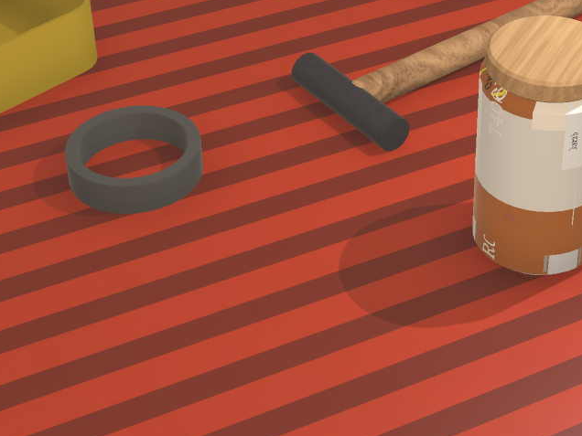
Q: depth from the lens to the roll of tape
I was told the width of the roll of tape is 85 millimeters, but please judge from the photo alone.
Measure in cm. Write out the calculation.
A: Actual size: about 9.0 cm
Edges: (66, 169), (201, 150)
Size in pixels = sqrt((201 - 66)^2 + (169 - 150)^2) = 136 px
Focal length: about 1380 px
Depth = focal length * actual size / size in pixels = 1380 * 9.0 / 136 = 91.3 cm
